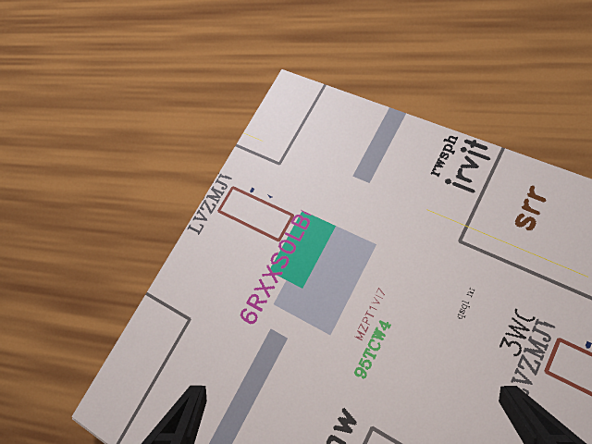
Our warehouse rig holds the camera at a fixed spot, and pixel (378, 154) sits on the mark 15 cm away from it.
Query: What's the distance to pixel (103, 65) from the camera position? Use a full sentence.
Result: Relative to the camera, pixel (103, 65) sits at a depth of 20 cm.
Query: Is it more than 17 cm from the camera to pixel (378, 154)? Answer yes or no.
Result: No
